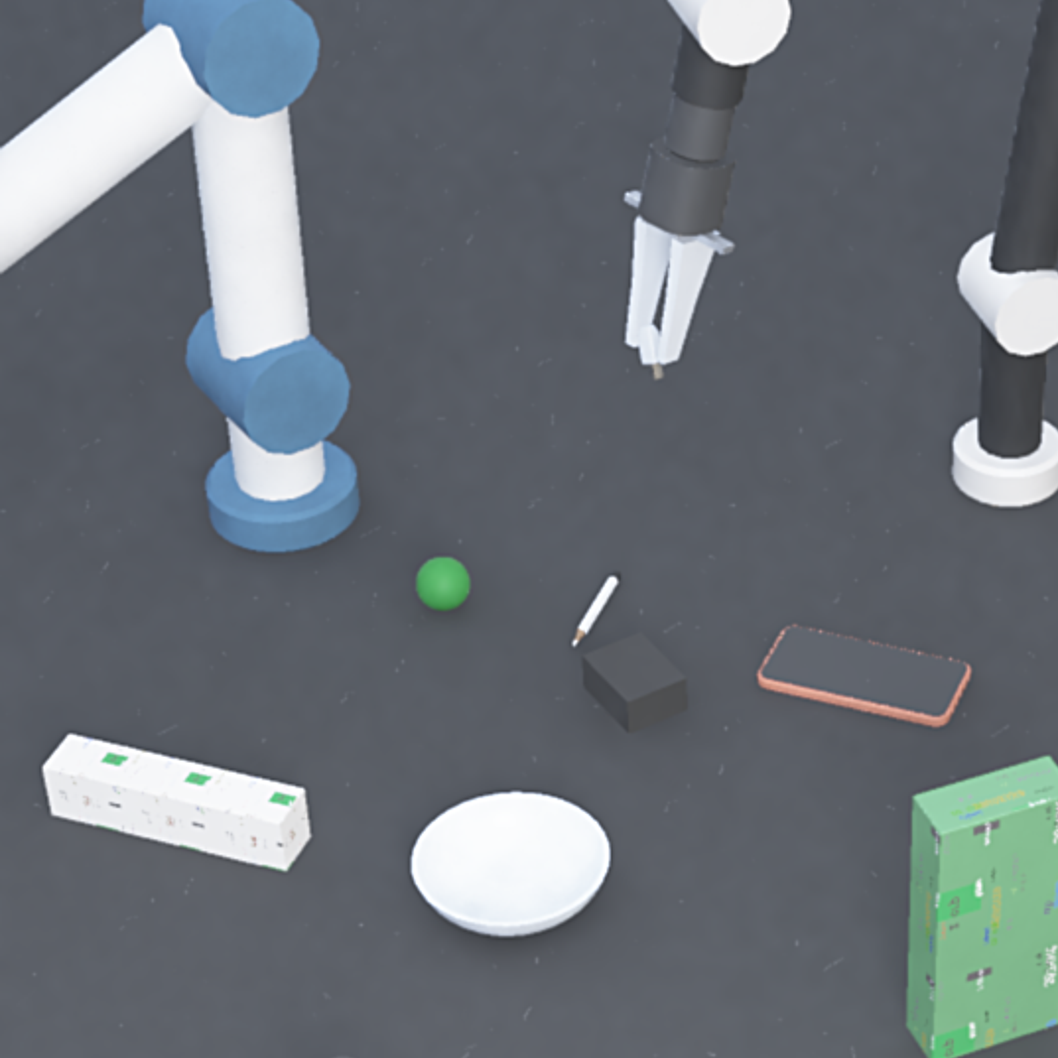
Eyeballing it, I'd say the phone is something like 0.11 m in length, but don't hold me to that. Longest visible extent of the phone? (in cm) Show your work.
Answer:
Depth: about 230.6 cm
Opposite edges: (769, 654), (959, 696)
Size in the image = sqrt((959 - 769)^2 + (696 - 654)^2) = 195 px
Focal length: about 3190 px
Physical size = depth * size in the image / focal length = 230.6 * 195 / 3190 = 14.1 cm
